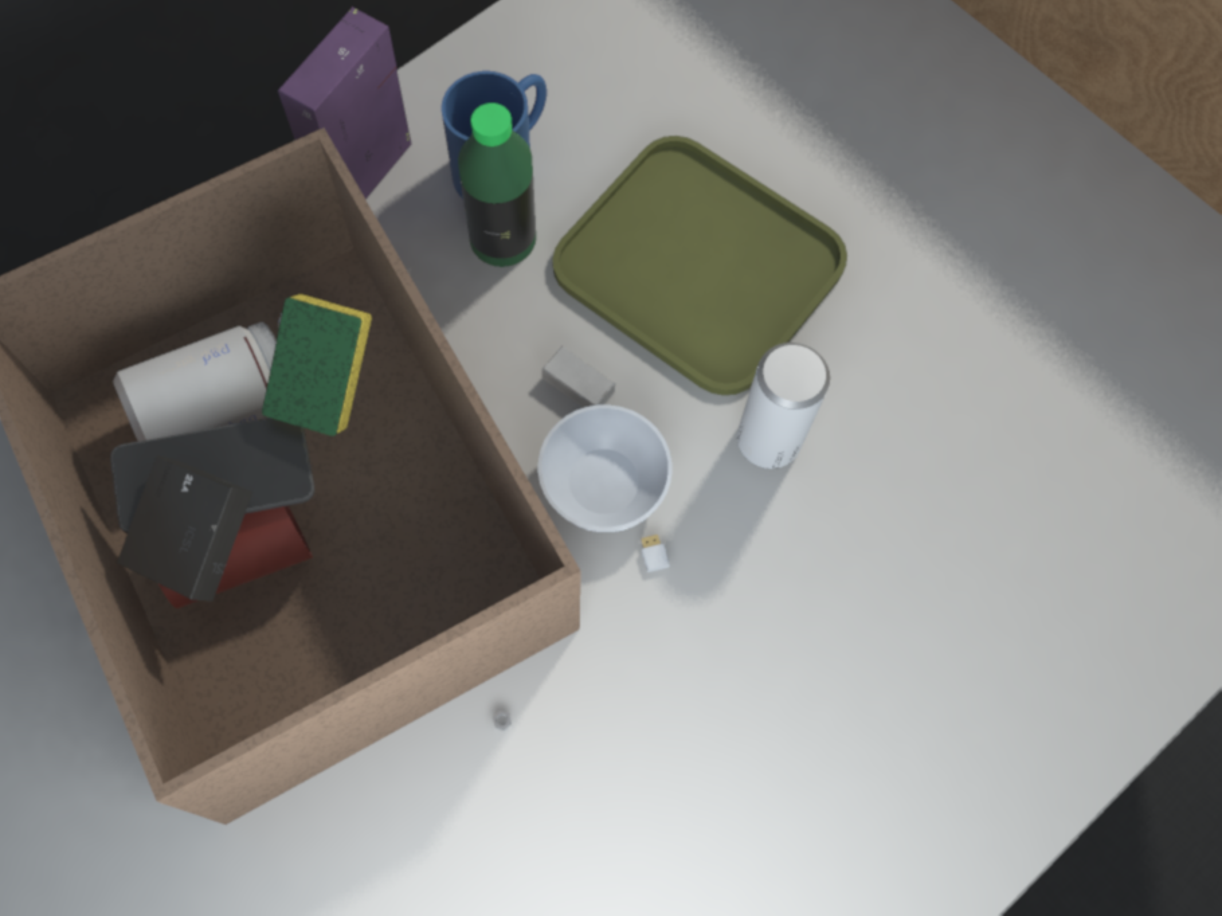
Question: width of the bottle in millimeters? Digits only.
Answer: 57

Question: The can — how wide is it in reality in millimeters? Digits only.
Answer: 49

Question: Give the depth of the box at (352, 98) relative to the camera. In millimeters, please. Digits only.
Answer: 1029

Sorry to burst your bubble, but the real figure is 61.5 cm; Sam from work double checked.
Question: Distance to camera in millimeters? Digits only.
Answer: 615

